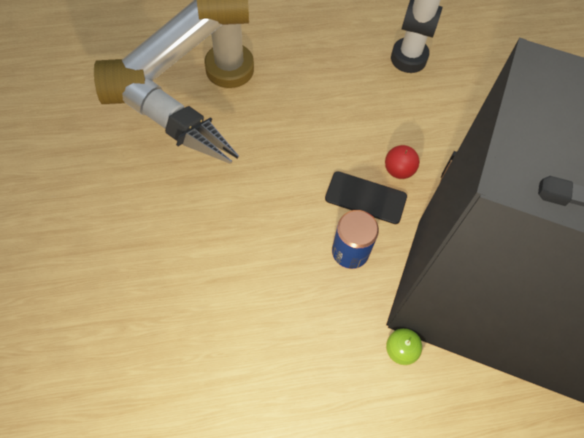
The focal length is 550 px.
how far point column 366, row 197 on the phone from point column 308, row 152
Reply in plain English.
Approximately 16 cm.
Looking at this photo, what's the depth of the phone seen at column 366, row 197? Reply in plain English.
I'd estimate 112 cm.
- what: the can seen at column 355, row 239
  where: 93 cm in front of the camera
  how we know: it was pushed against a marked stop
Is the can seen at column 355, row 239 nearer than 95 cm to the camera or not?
Yep.
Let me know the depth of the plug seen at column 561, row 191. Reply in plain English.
It's 53 cm away.
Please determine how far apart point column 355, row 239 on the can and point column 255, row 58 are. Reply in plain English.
53 cm
